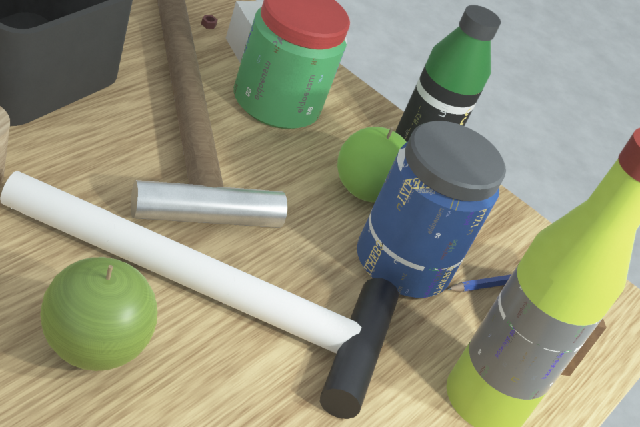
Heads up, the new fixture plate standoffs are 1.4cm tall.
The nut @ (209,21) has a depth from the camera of 90.5cm.
